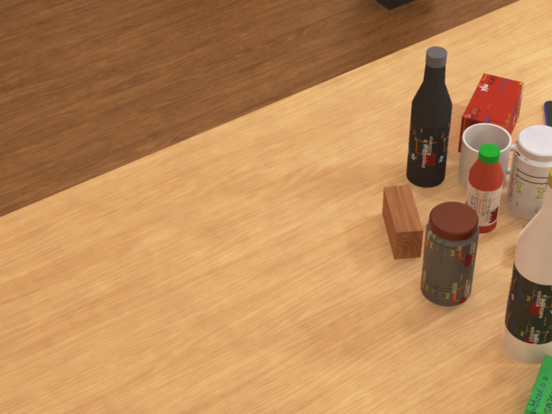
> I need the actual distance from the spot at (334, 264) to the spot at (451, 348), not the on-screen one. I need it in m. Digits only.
0.22
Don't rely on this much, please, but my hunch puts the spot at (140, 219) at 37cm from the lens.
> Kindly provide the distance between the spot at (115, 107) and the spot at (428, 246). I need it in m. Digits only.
1.68
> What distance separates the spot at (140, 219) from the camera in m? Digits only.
1.8
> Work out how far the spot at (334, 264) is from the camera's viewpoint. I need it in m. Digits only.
1.73
